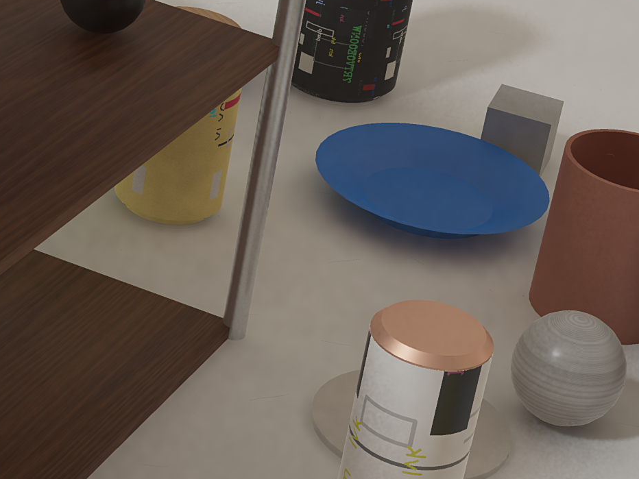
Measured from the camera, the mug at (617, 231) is 123.2 cm away.
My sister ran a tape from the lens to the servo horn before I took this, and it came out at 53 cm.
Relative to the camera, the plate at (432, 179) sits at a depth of 139.8 cm.
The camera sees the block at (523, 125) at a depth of 141.5 cm.
